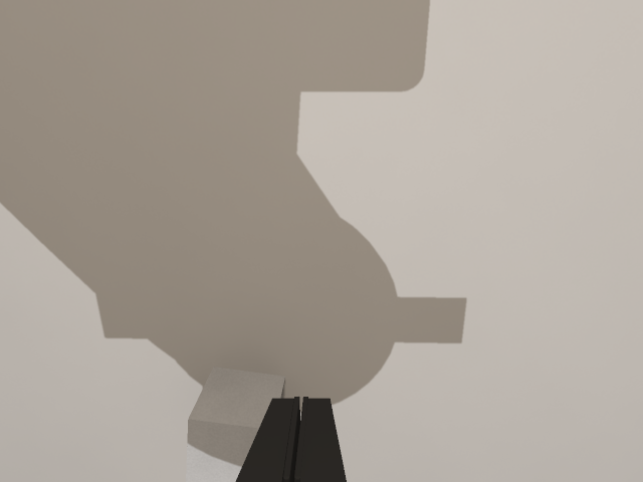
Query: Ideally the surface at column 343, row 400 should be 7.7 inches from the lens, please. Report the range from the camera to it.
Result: It's 6.8 inches away.
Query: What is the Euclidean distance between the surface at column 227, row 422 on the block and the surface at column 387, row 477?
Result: Around 3.3 inches, point to point.
